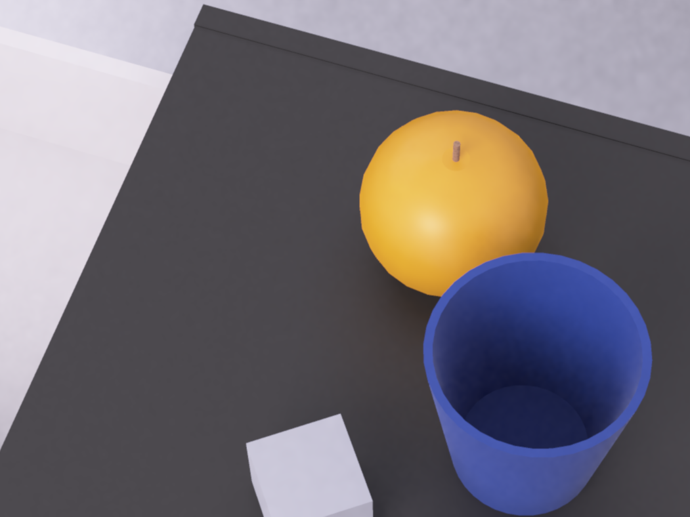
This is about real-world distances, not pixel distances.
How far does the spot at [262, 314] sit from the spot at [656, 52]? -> roughly 523 mm
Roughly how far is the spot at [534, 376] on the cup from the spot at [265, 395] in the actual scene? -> roughly 98 mm
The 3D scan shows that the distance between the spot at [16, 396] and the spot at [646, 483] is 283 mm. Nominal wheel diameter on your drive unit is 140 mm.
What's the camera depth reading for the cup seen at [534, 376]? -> roughly 732 mm
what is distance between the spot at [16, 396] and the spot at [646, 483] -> 283 mm
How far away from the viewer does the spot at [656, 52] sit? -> roughly 1210 mm
